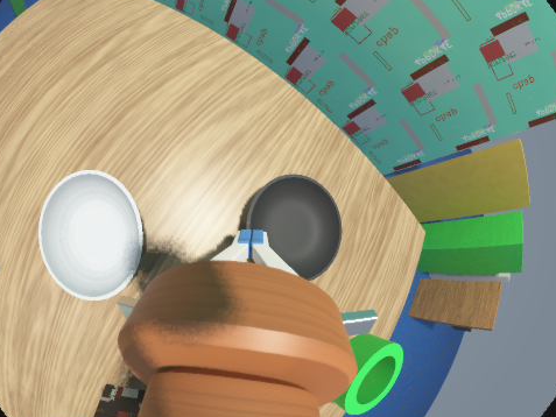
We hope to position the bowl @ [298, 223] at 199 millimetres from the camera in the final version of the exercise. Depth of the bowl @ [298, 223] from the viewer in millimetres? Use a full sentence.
The distance from the camera to the bowl @ [298, 223] is 214 millimetres.
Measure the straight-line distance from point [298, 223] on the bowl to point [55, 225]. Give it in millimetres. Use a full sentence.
Going straight from point [298, 223] on the bowl to point [55, 225] covers 230 millimetres.
